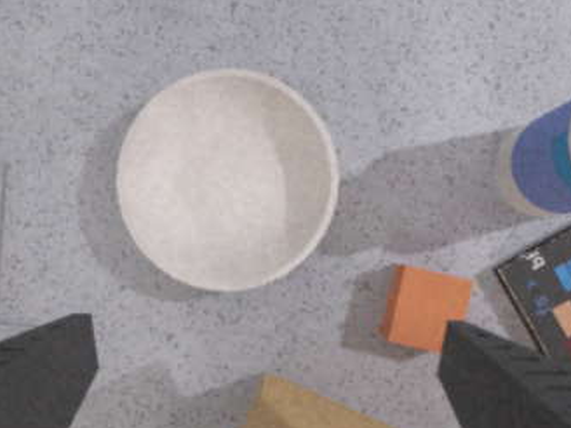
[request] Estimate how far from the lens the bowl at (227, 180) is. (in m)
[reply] about 0.2 m
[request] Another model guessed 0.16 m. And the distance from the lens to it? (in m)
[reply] about 0.2 m
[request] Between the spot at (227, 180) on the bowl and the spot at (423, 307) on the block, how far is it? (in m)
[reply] about 0.1 m
